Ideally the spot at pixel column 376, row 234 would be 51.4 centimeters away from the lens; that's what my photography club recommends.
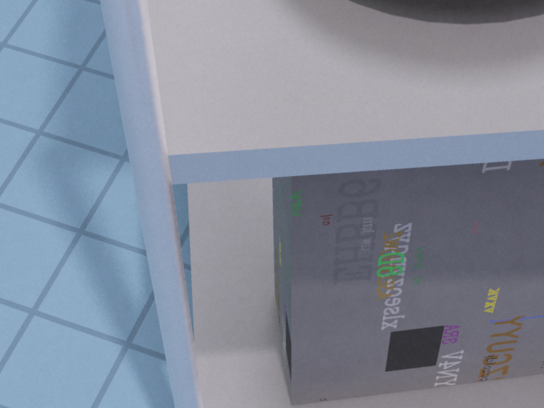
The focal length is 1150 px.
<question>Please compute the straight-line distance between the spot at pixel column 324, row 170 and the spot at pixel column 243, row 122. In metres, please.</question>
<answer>0.03 m</answer>
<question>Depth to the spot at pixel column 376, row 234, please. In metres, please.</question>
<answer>0.457 m</answer>
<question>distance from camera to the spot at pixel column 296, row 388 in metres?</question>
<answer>0.557 m</answer>
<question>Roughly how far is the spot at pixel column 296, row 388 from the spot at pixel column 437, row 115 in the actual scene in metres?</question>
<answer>0.234 m</answer>
